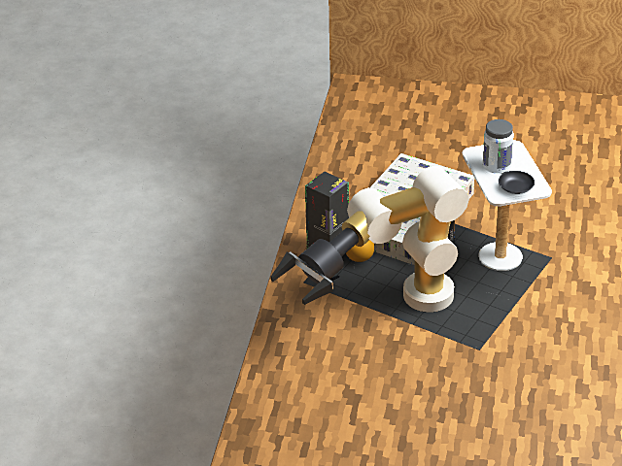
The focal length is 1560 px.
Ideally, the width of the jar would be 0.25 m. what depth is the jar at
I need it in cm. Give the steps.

Real size ≈ 6.1 cm
Edge pixels: (484, 146), (512, 146)
Apparent size = 512 - 484 = 28 px
Depth = focal length · real size / apparent size = 1560 · 6.1 / 28 = 339.9 cm
